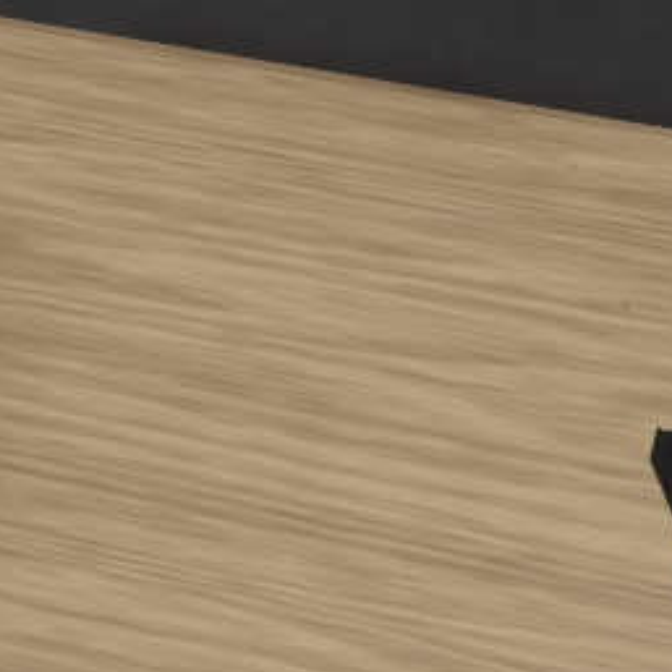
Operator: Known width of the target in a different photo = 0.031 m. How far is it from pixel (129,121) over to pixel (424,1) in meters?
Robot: 0.95 m.
